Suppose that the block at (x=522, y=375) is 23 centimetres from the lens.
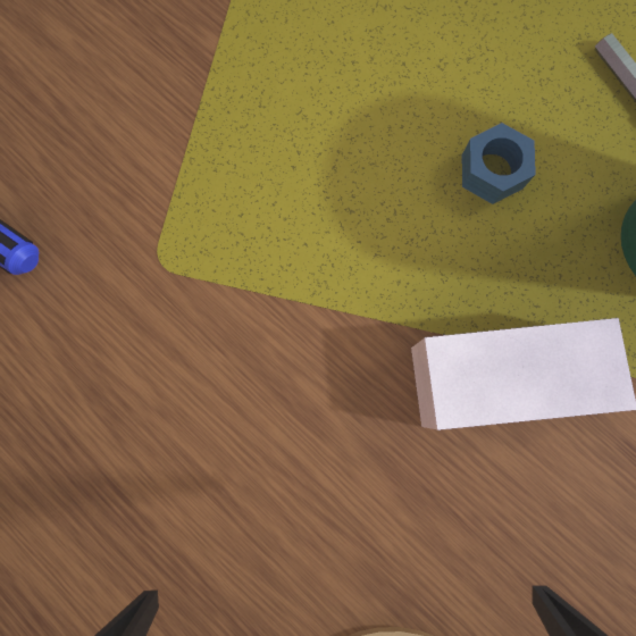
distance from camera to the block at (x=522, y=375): 23 centimetres
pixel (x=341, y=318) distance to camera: 28 centimetres
